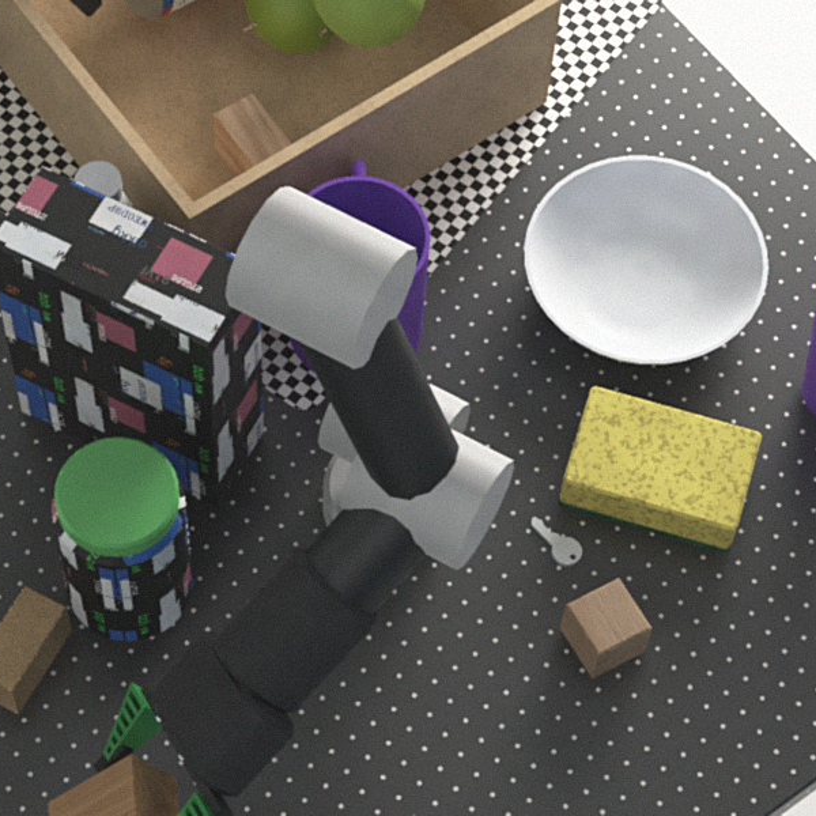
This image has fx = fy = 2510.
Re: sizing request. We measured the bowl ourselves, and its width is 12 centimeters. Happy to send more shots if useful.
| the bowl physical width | 12 centimeters |
